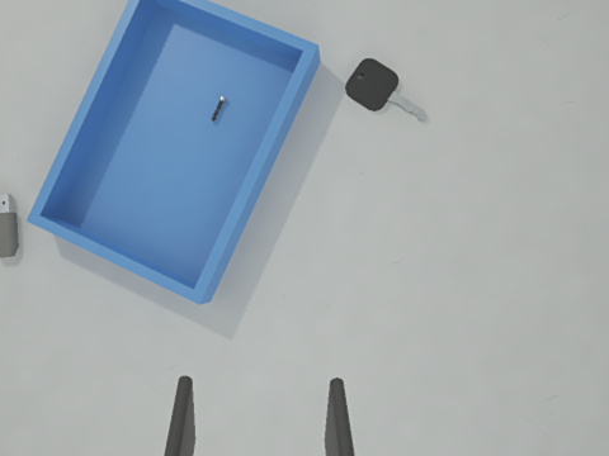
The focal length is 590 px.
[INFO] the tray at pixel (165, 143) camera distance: 0.356 m
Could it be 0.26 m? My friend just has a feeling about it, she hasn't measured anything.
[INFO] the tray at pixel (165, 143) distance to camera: 0.356 m
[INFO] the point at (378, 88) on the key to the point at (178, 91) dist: 0.121 m
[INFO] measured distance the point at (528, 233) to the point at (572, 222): 0.025 m
